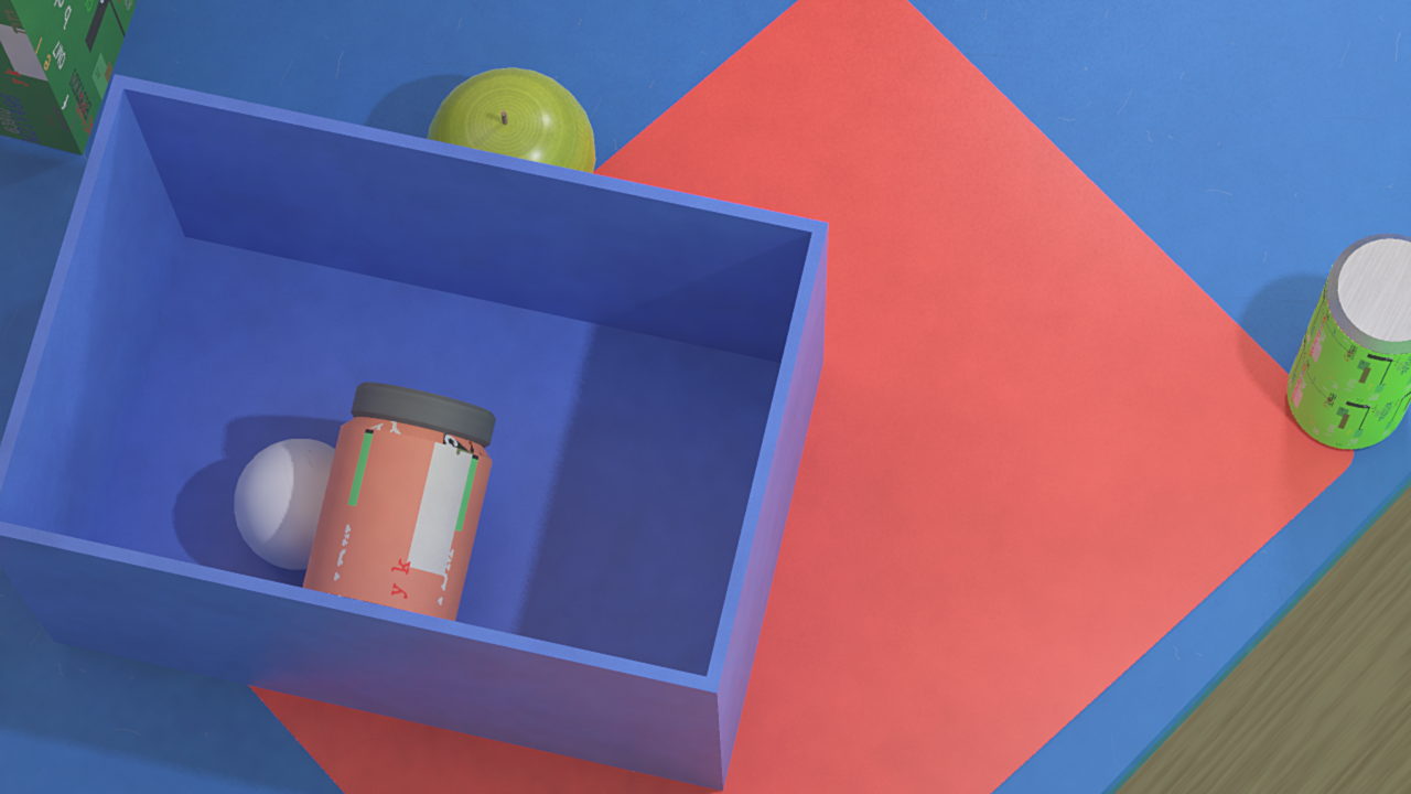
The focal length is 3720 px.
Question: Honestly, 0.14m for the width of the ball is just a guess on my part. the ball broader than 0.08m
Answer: no

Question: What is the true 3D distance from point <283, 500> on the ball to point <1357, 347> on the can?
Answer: 0.46m or so.

